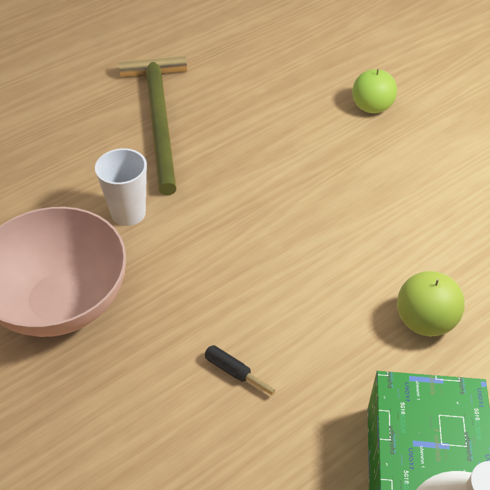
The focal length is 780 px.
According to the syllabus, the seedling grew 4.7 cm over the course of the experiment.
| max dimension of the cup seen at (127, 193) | 10.3 cm |
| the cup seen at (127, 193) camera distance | 101.2 cm |
